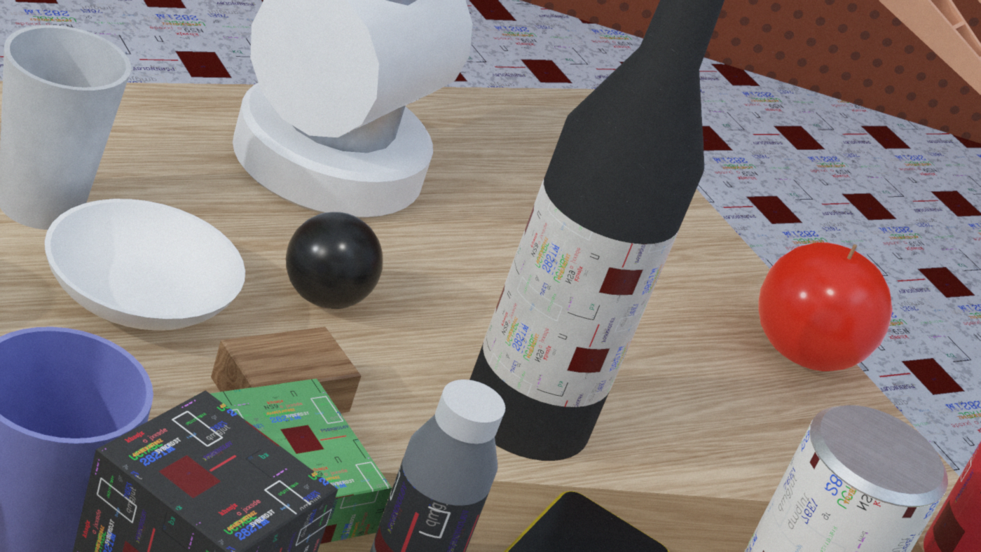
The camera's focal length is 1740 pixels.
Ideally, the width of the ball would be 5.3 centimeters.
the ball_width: 5.5 centimeters
